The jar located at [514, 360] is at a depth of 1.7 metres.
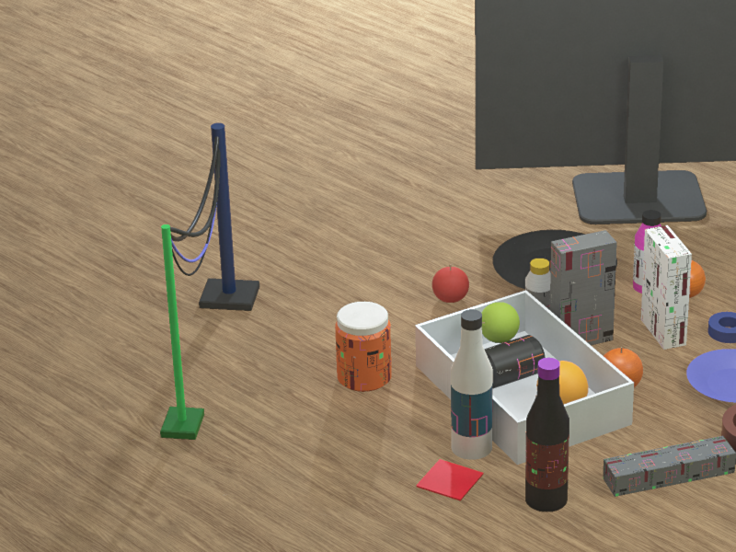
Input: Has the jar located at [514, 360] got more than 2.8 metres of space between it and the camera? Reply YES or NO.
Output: NO
